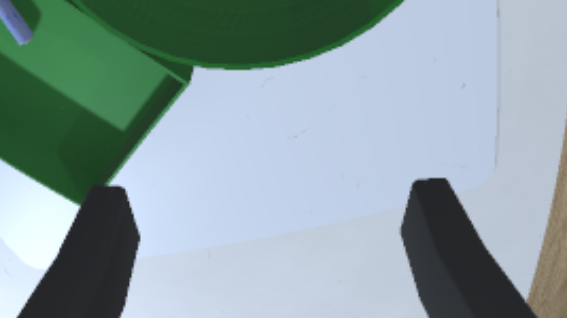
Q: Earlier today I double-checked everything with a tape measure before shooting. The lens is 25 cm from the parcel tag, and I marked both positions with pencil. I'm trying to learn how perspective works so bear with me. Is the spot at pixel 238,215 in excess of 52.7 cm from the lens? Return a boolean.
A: false
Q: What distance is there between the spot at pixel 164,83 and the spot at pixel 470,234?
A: About 21.4 cm, straight-line.
